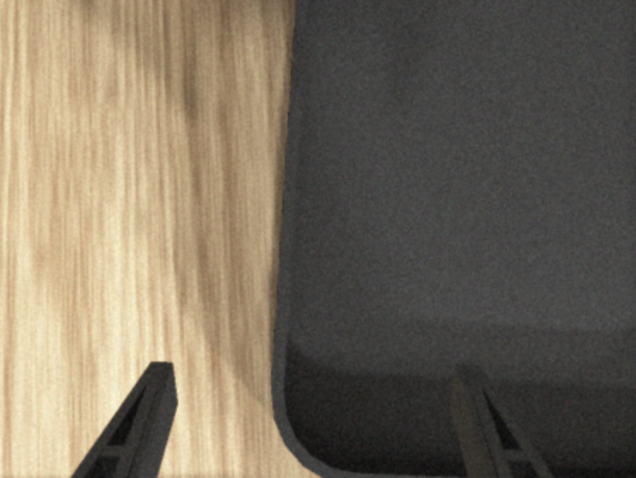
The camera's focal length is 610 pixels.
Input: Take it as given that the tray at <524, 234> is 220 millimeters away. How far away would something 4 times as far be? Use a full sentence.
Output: It works out to 880 millimeters.
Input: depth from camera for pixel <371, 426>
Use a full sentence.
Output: The camera sees pixel <371, 426> at a depth of 205 millimeters.
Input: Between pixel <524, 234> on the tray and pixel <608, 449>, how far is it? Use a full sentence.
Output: In the real scene, pixel <524, 234> on the tray and pixel <608, 449> are separated by 79 millimeters, point to point.
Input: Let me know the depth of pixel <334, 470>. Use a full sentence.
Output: In camera coordinates, pixel <334, 470> has a depth of 179 millimeters.
